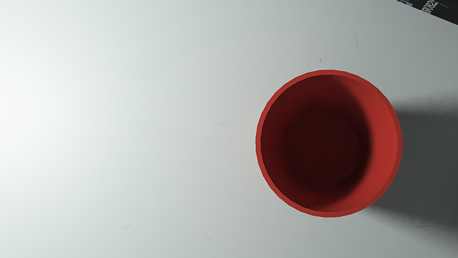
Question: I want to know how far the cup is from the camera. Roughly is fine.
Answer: 47 cm

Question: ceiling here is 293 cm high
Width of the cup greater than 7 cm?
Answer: yes

